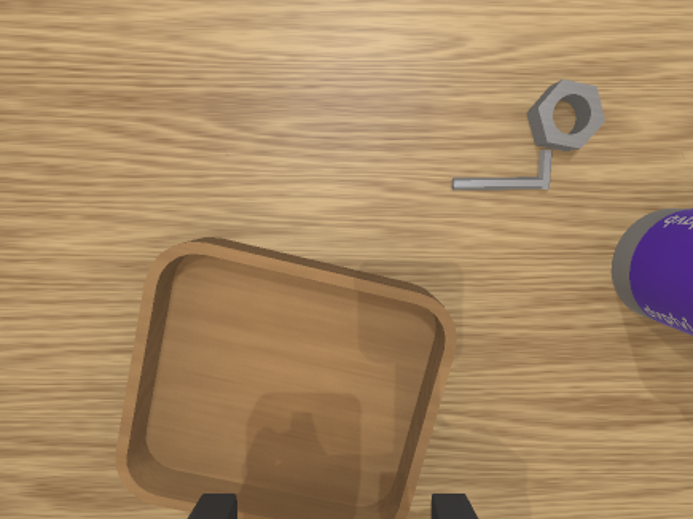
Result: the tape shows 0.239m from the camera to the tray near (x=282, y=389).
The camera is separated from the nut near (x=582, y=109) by 0.219m.
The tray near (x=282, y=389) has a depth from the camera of 0.239m.
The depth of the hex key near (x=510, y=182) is 0.225m.
